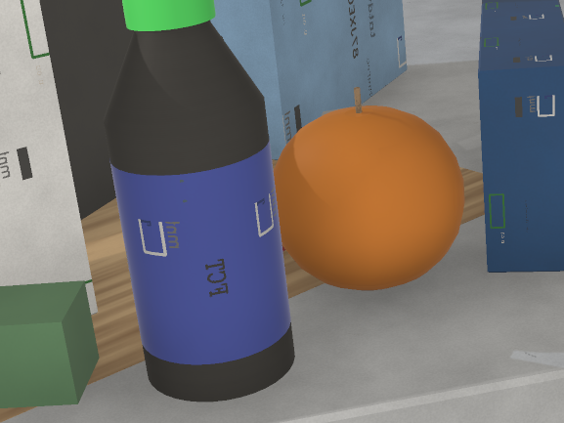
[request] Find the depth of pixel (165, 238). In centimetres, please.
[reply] 35.4
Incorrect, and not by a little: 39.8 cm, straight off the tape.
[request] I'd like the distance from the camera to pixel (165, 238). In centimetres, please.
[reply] 39.8
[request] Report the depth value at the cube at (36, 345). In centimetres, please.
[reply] 42.2
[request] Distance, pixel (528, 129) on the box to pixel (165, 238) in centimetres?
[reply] 17.5
